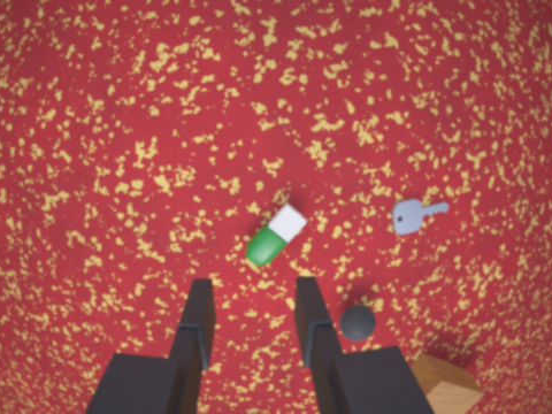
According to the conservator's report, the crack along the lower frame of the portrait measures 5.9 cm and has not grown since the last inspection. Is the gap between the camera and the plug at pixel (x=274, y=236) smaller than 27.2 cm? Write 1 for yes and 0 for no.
1
